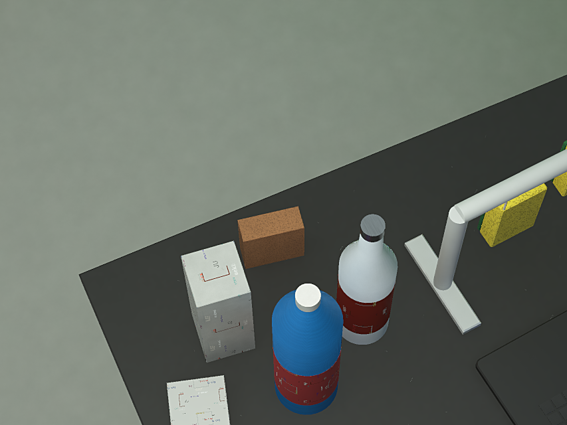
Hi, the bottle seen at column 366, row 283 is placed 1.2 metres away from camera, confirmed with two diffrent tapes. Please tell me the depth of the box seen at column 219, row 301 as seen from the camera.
That's 1.19 metres.

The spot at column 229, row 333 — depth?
It's 1.27 metres away.

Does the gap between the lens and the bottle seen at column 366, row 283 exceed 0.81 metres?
yes

